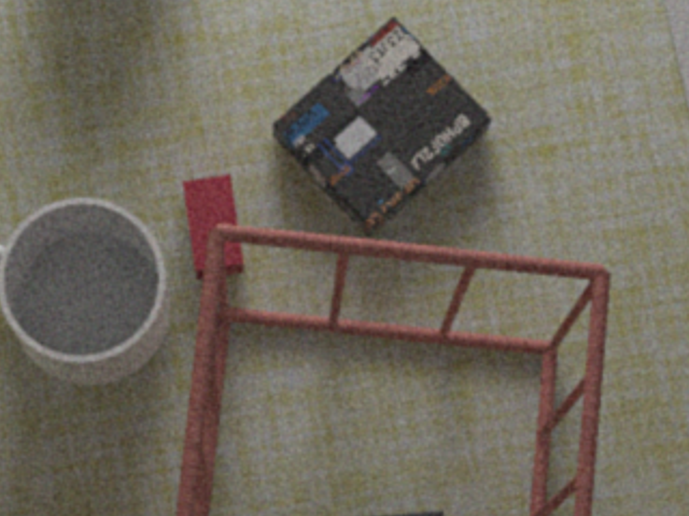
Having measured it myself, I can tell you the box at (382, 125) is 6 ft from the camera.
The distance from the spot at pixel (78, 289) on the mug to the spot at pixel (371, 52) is 1 ft.
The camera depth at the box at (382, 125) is 6 ft.
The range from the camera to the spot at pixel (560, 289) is 6 ft.
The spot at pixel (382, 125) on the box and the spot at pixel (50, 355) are 1 ft apart.
